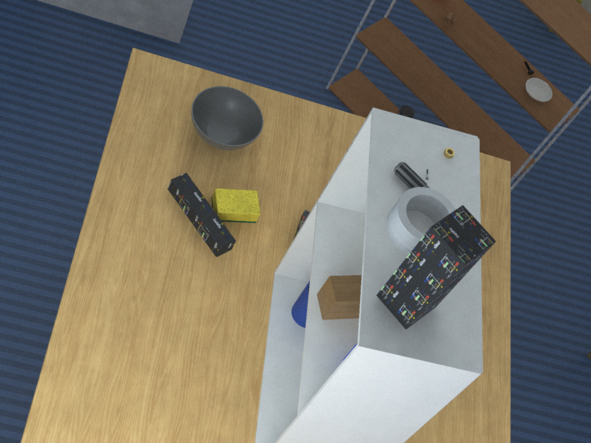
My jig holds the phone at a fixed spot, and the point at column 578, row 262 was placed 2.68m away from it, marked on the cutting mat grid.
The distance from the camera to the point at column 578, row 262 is 2.68m.
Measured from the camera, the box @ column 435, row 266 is 1.08m away.
